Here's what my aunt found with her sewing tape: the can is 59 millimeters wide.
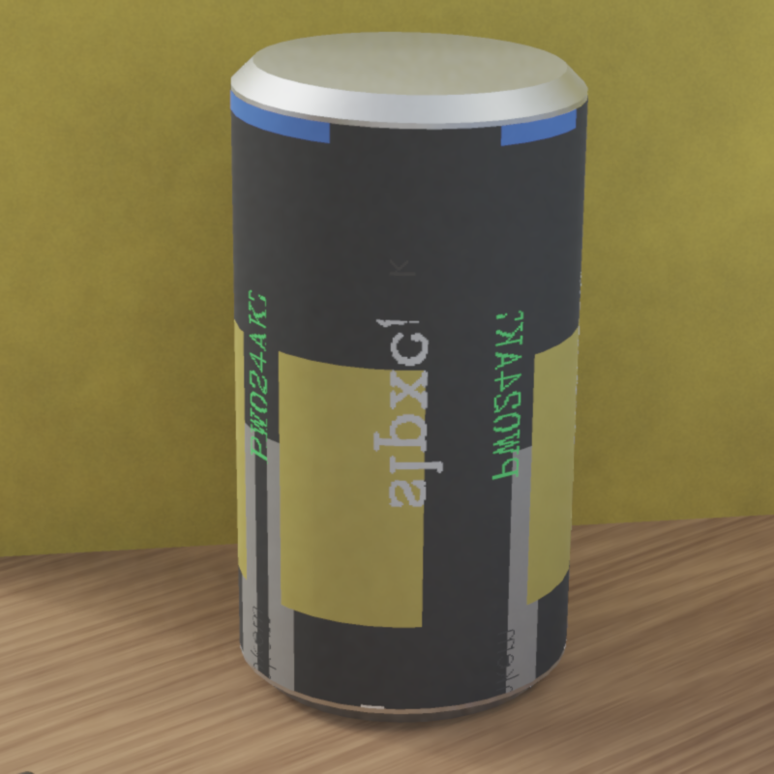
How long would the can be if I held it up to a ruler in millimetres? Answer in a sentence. The overall length of the can works out to 122 millimeters.
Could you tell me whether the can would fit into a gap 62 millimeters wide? Yes
